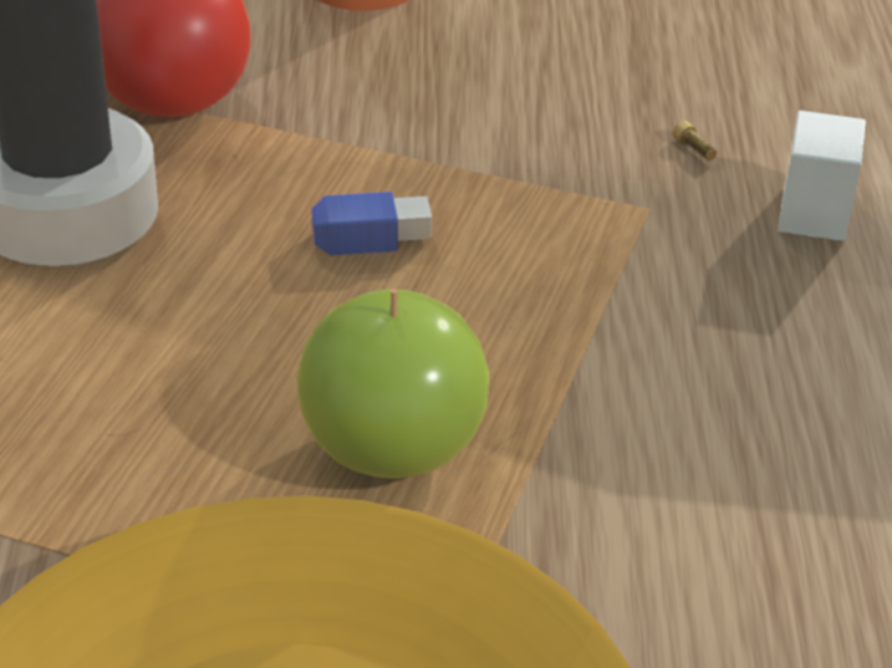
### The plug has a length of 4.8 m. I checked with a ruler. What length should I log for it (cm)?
About 4.8 cm, going by the photo. Is 4.8 m a typo?

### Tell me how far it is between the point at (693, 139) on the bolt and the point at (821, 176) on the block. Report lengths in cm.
about 7.9 cm

